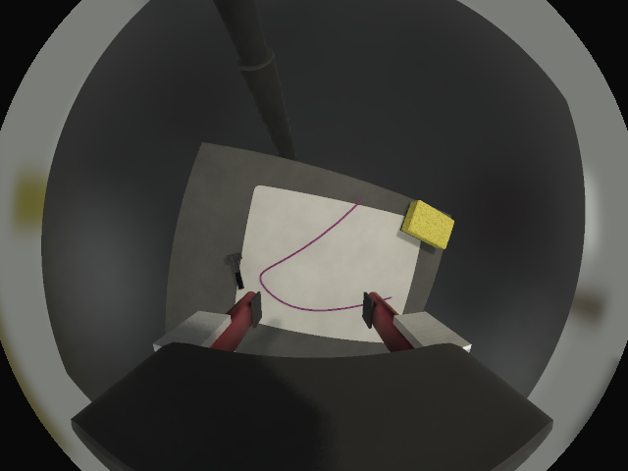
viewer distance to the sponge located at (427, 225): 33cm
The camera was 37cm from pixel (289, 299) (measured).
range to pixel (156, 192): 119cm
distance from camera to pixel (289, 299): 37cm
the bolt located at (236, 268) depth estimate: 35cm
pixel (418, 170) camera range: 120cm
